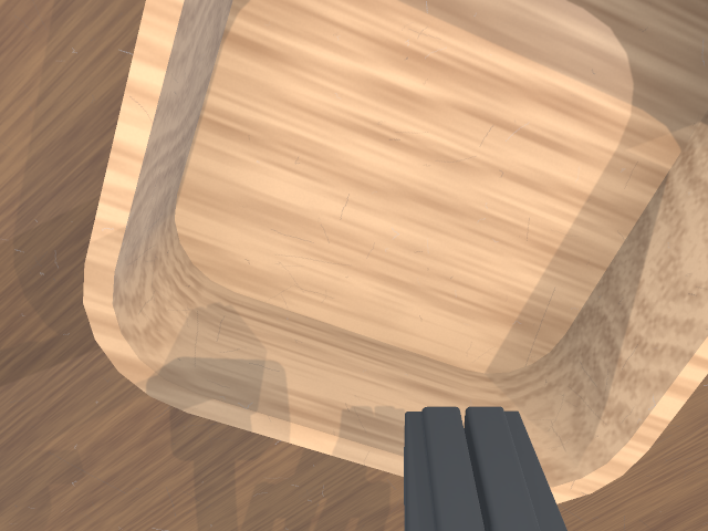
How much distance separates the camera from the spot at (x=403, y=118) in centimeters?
Depth: 21.4 cm.
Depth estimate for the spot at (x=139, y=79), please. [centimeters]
That's 14.6 cm.
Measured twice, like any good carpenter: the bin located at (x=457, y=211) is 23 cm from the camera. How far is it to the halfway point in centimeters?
That comes to 11.5 cm.
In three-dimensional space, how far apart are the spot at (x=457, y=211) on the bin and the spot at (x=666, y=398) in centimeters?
I get 9.4 cm.
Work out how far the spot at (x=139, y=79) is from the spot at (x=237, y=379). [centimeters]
I get 9.7 cm.
